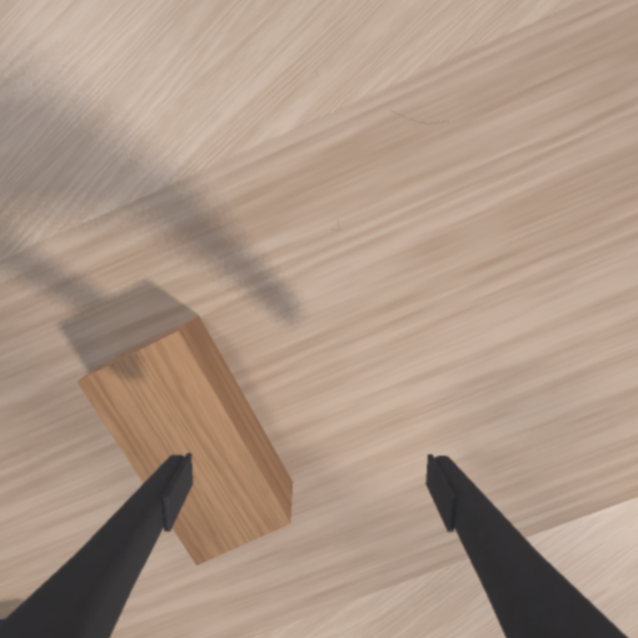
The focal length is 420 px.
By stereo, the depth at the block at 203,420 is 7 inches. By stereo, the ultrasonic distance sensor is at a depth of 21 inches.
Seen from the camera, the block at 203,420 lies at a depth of 7 inches.
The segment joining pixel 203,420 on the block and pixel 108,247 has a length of 4 inches.
